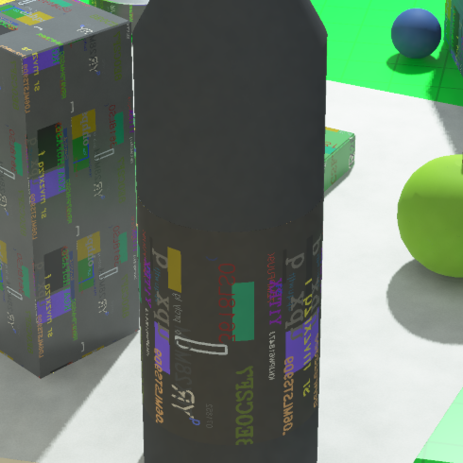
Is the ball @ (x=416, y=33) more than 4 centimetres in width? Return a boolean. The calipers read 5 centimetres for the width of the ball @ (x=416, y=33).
True
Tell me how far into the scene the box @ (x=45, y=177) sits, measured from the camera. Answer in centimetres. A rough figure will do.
The camera sees the box @ (x=45, y=177) at a depth of 114 centimetres.
